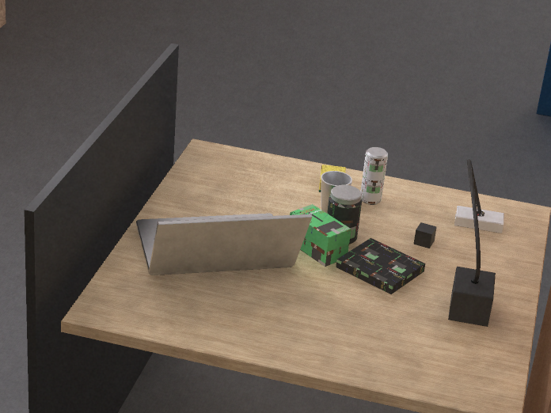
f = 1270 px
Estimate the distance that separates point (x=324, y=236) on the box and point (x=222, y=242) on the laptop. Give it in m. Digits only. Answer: 0.25
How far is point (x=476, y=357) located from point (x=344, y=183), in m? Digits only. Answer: 0.6
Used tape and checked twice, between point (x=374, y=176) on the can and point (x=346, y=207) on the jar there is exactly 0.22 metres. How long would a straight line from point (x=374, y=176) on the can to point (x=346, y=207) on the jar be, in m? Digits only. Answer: 0.22
